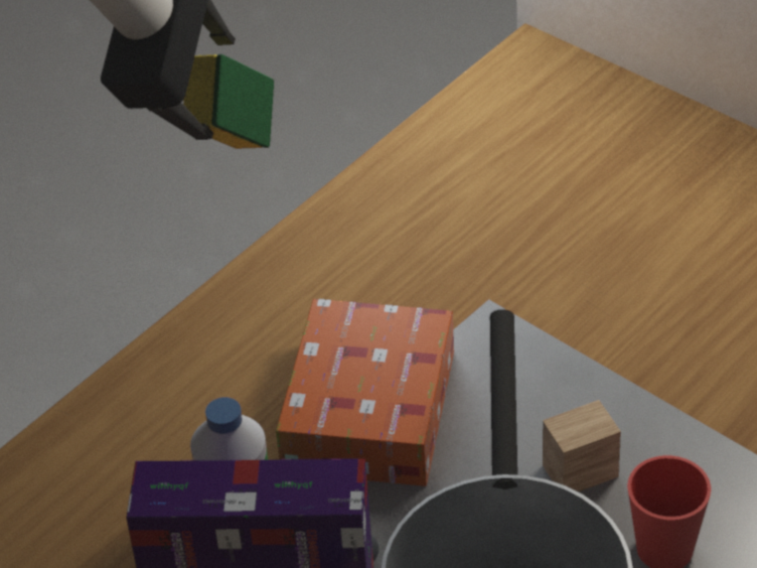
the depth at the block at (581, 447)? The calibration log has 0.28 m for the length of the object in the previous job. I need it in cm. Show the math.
Physical span ~ 7.7 cm
Edges: (542, 462), (620, 434)
Span in the image = sqrt((620 - 542)**2 + (462 - 434)**2) = 83 px
Focal length ~ 2120 px
Depth = focal length * physical span / span in the image = 2120 * 7.7 / 83 = 196.7 cm
